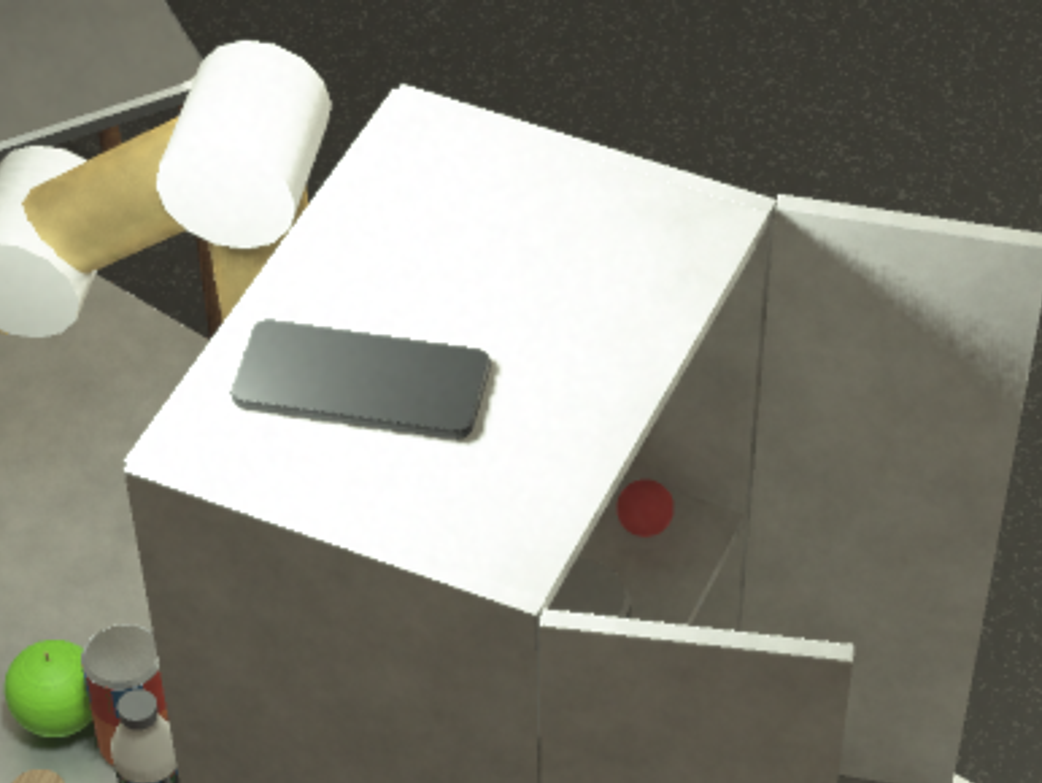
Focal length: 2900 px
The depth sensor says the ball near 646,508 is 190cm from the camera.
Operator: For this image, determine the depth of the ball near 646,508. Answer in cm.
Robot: 190cm
